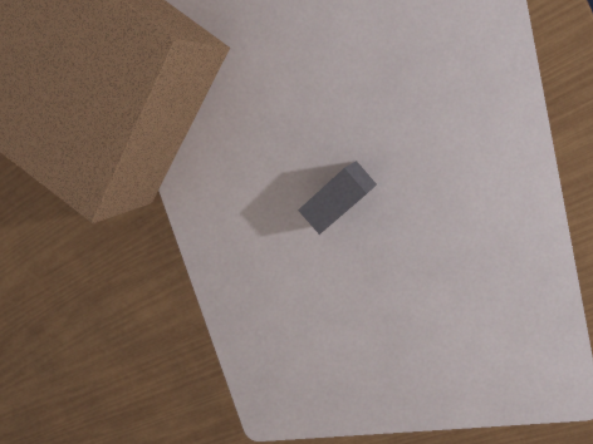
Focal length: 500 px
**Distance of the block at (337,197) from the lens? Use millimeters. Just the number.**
348

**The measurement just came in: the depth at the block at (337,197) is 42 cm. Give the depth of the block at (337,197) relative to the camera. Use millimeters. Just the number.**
420

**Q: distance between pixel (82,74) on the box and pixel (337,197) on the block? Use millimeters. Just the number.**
229

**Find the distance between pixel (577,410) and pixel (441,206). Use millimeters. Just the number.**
227

